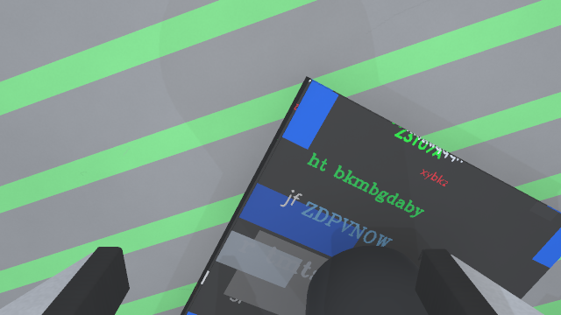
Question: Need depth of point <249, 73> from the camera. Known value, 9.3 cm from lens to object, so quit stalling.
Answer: 9.3 cm

